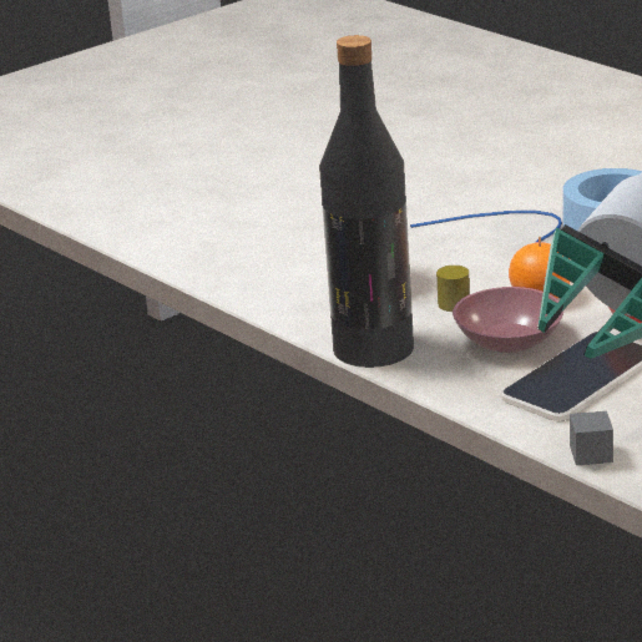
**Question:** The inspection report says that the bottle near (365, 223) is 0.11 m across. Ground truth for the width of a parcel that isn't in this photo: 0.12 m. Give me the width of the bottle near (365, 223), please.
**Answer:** 0.11 m

